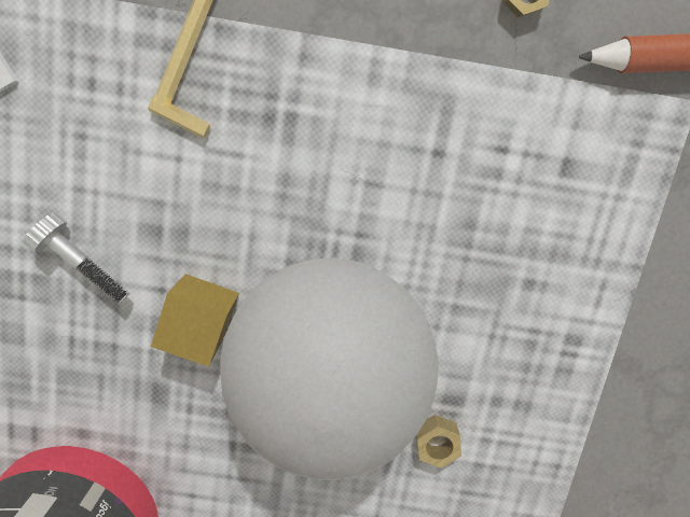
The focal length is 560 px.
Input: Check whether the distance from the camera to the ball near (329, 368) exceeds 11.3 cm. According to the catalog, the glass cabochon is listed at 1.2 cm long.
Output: yes
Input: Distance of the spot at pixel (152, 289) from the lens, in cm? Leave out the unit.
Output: 20.2
